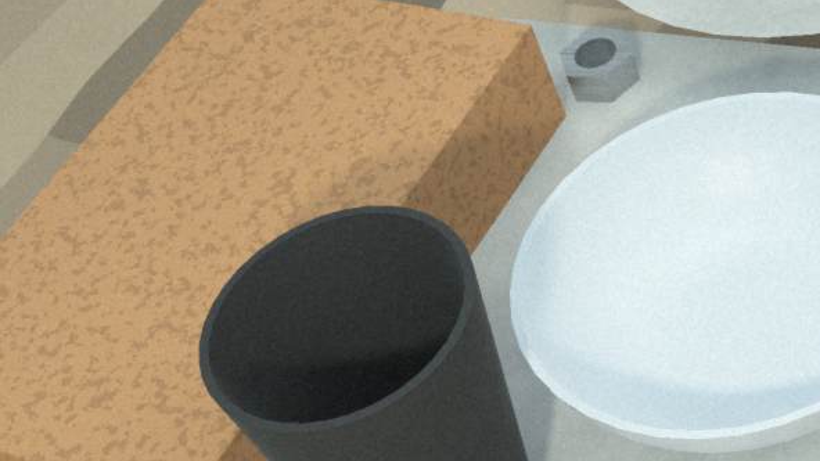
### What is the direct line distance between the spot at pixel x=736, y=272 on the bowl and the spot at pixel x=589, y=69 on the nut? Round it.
The distance is about 5 inches.

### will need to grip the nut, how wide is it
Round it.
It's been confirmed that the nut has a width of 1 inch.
The stated value is 1 inch.

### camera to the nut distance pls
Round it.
The depth is 30 inches.

